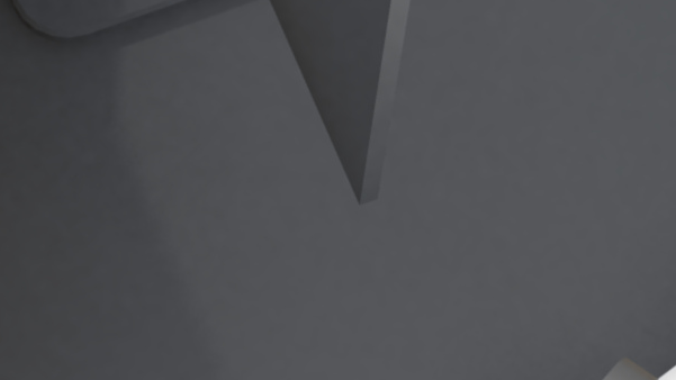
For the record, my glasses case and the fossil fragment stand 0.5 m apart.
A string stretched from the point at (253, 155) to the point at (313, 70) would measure 0.16 m.
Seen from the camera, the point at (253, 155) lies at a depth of 1.95 m.
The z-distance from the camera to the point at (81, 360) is 1.91 m.
